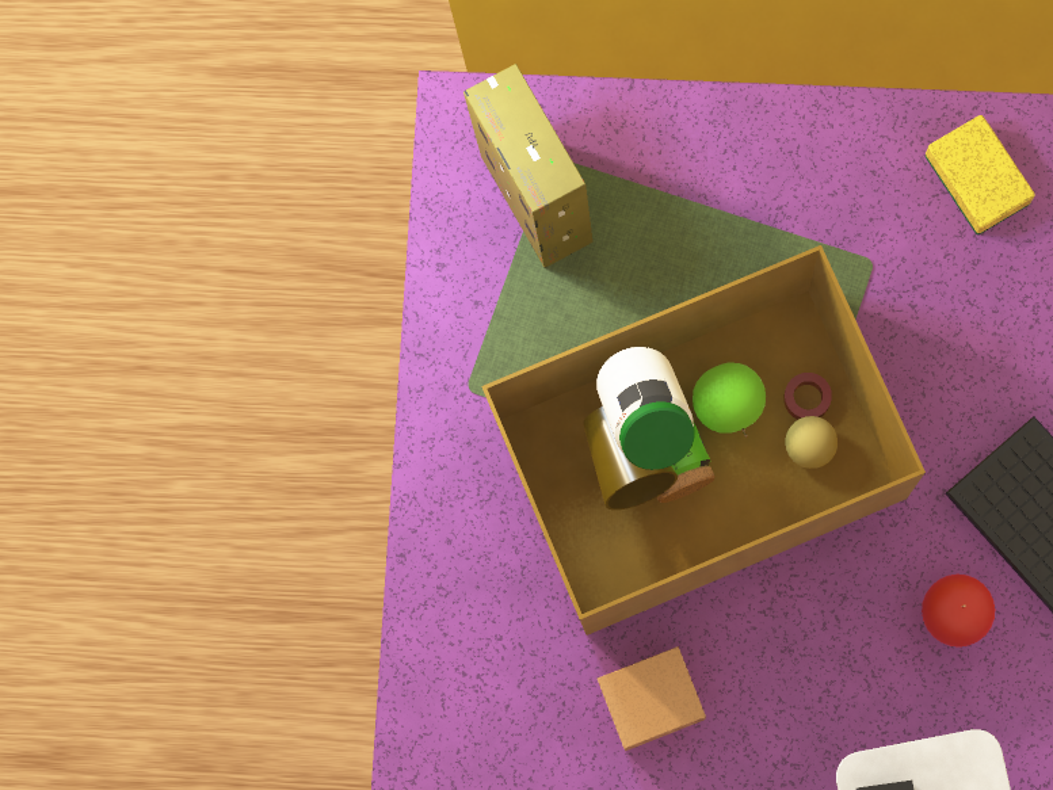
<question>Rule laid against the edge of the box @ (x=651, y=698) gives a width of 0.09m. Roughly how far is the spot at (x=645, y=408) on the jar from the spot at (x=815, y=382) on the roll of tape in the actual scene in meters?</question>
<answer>0.29m</answer>
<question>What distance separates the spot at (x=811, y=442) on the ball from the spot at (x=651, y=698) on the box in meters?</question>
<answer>0.32m</answer>
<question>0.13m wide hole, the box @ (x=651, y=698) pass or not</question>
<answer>Yes</answer>
